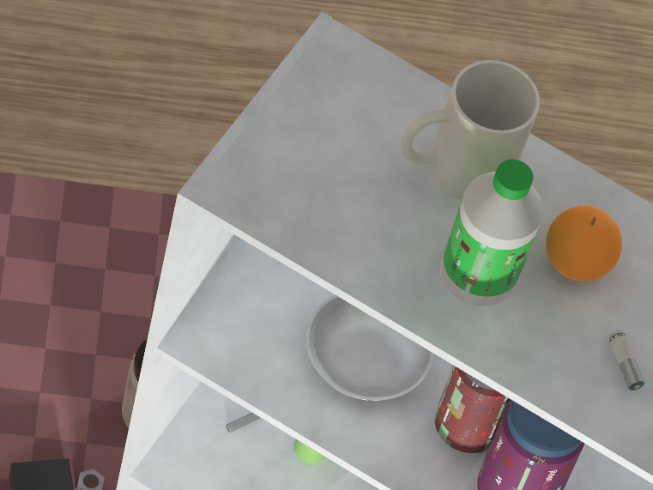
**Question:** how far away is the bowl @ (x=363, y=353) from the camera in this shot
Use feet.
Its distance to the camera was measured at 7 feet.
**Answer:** 7 feet

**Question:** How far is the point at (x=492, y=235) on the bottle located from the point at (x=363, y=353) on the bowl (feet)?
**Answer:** 0.9 feet

